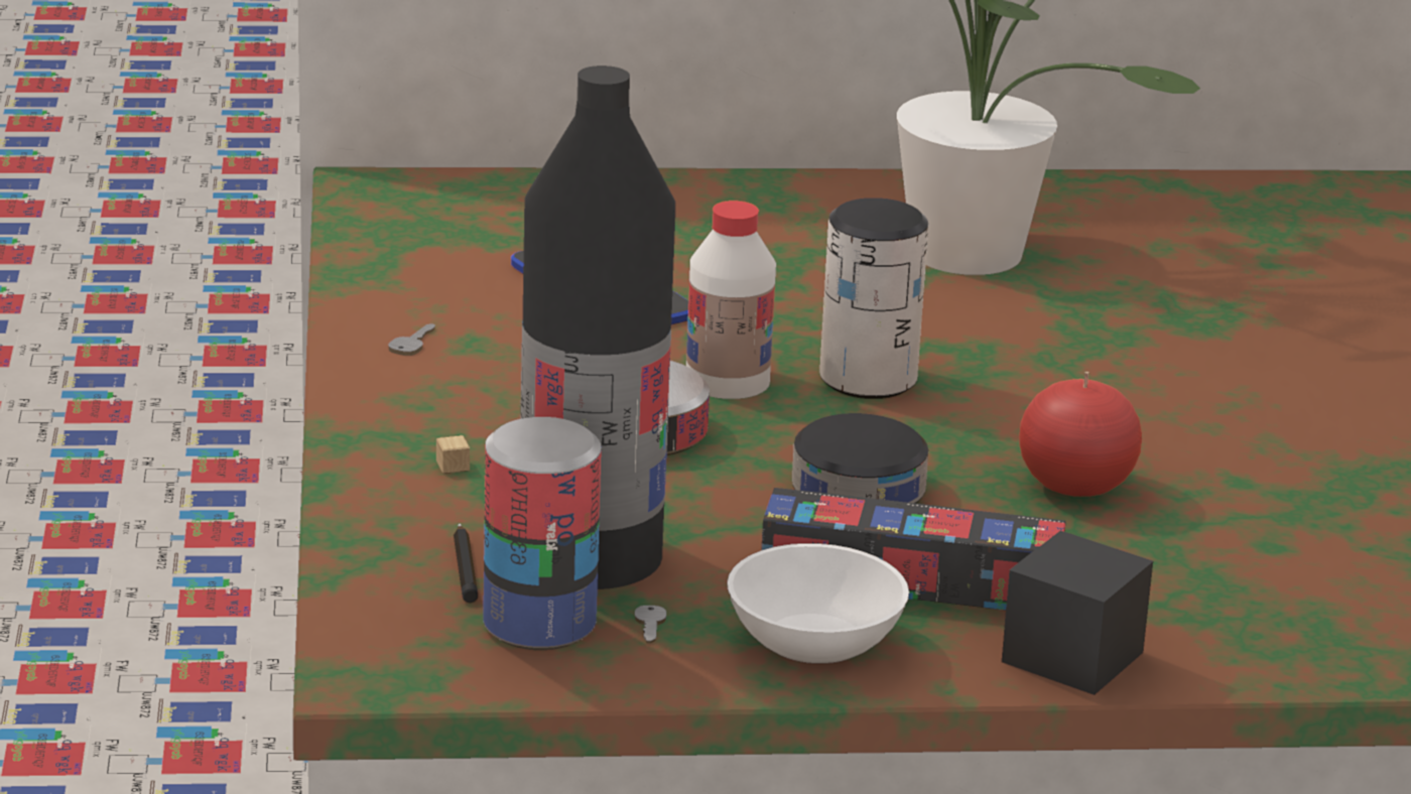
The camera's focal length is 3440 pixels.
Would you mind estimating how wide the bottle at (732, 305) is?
0.06 m
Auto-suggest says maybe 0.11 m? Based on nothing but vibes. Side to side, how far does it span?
0.06 m
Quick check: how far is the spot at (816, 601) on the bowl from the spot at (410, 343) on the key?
0.44 m
